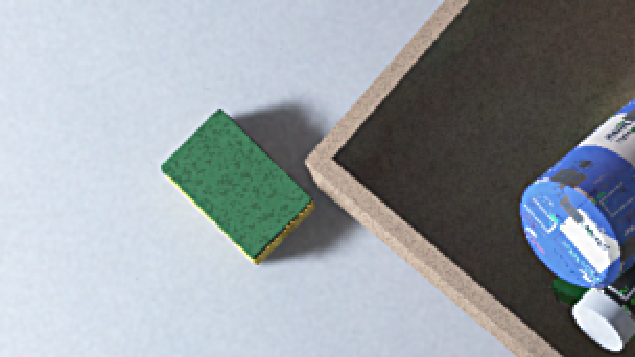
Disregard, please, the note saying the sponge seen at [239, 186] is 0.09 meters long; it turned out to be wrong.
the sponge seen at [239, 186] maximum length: 0.1 meters
